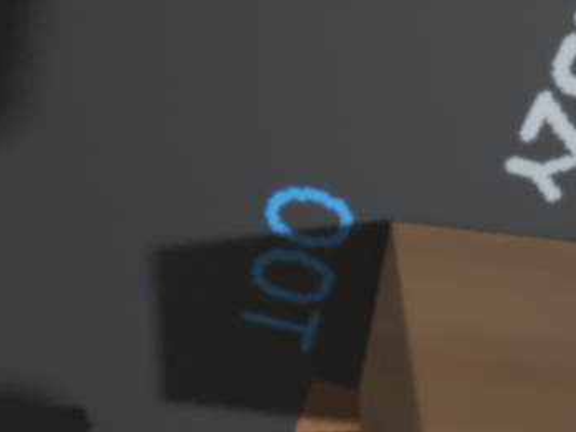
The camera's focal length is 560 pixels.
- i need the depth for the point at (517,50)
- 6.6 cm
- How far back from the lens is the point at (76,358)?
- 9.3 cm
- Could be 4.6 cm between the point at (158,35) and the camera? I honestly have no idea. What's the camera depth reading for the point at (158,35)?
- 6.9 cm
